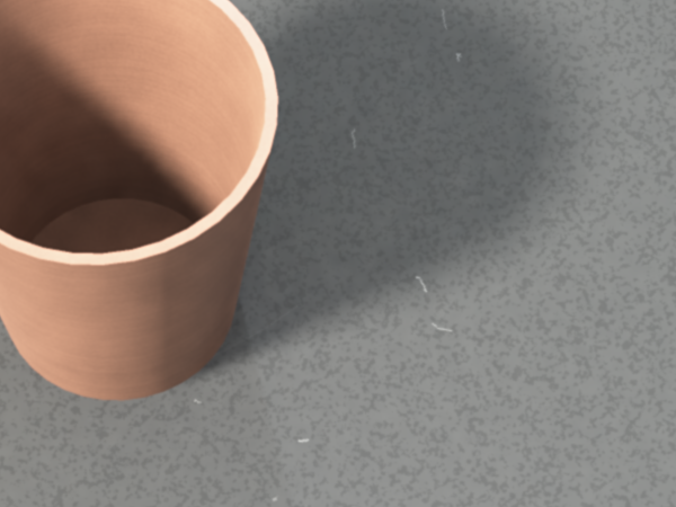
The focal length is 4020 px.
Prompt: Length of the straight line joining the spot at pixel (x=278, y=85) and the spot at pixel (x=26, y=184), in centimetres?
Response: 8.5 cm.

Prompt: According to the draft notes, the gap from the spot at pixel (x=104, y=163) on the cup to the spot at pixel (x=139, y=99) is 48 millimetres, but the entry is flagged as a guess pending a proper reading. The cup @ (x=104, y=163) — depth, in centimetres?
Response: 108.2 cm.

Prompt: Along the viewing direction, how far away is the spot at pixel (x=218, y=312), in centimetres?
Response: 104.5 cm.

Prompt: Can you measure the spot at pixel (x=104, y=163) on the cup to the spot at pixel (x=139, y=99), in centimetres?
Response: 3 cm.

